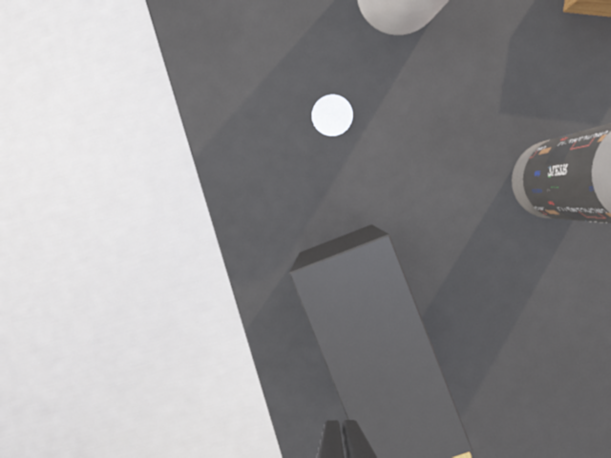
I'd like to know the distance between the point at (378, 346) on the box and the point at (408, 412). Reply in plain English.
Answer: Straight line: 0.034 m.
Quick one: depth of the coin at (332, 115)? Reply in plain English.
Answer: I'd estimate 0.263 m.
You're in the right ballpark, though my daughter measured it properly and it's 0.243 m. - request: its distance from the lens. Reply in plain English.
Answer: 0.243 m.
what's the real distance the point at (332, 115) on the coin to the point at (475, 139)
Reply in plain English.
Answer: Straight line: 0.083 m.
